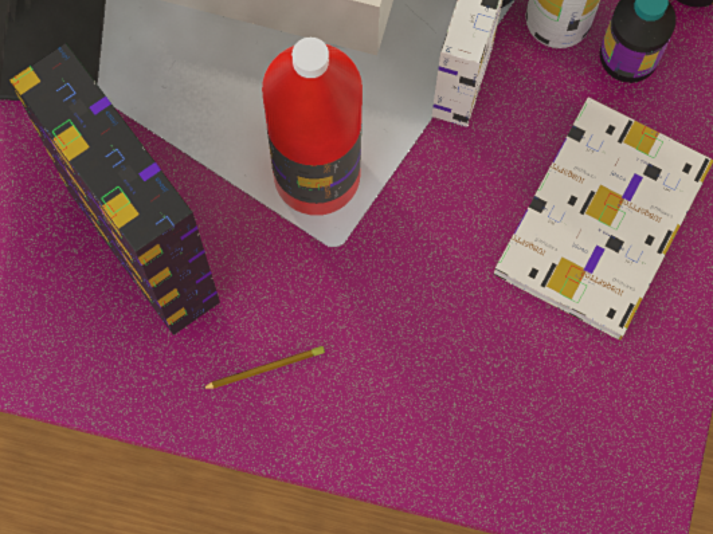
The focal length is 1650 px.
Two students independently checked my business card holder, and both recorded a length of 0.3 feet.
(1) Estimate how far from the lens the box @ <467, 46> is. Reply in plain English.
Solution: The camera sees the box @ <467, 46> at a depth of 5 feet.
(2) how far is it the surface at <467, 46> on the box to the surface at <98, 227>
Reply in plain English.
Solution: In the real scene, the surface at <467, 46> on the box and the surface at <98, 227> are separated by 1.3 feet, point to point.
